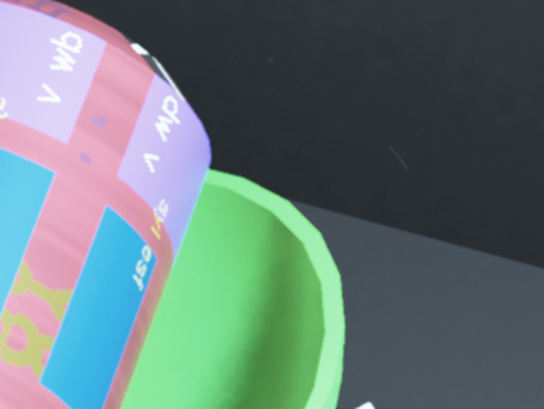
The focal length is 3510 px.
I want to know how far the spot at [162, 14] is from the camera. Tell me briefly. Maybe 694 millimetres.
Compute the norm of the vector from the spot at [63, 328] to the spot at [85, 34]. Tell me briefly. roughly 48 millimetres
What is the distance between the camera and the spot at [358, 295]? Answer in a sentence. Its depth is about 728 millimetres.
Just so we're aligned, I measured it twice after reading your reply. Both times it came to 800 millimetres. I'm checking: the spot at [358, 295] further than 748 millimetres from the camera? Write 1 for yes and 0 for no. 1
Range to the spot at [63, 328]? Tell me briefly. Depth: 586 millimetres.
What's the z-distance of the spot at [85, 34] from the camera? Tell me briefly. 602 millimetres.
